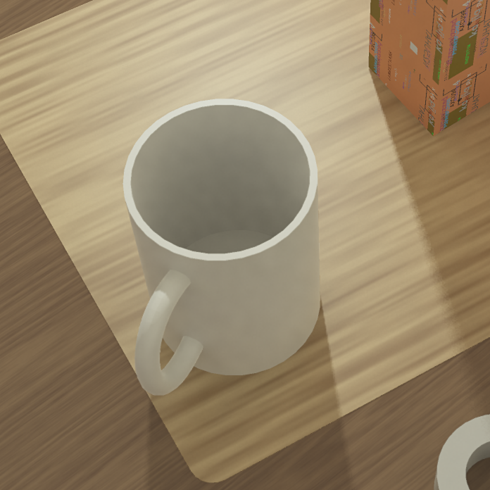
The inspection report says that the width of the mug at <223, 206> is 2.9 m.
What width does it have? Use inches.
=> It looks closer to 2.9 inches, so I'd double-check that 2.9 m.
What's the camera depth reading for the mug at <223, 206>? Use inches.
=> 24.4 inches
